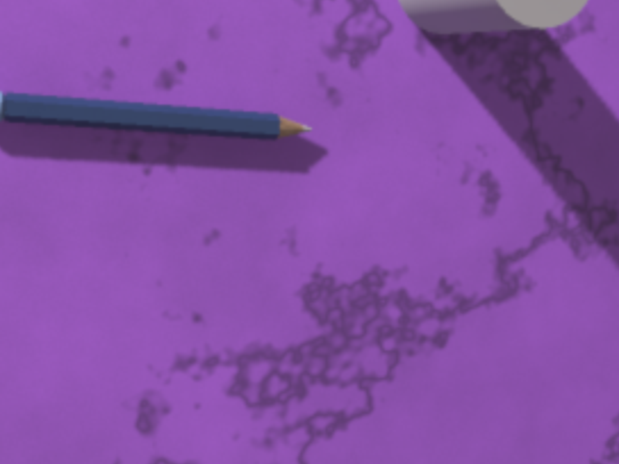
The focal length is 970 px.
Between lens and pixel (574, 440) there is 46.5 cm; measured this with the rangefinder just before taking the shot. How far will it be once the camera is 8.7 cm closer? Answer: That comes to 37.8 cm.
